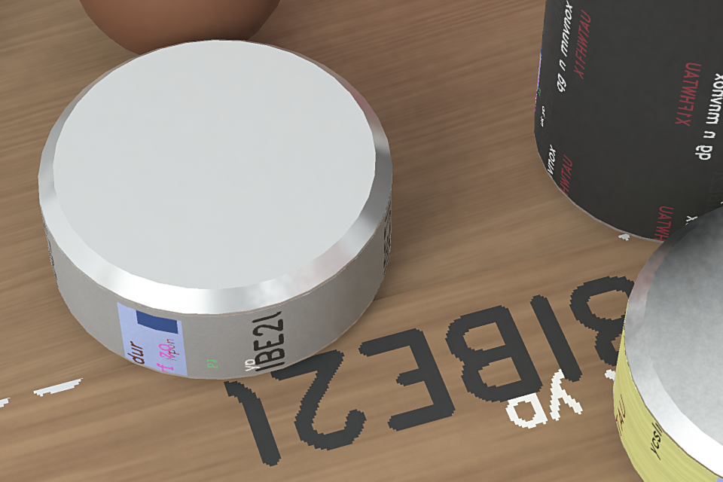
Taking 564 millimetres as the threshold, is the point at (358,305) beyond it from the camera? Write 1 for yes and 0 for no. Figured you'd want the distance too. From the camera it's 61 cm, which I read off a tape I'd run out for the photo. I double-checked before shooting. 1
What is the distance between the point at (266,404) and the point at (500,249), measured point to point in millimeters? 89 millimetres
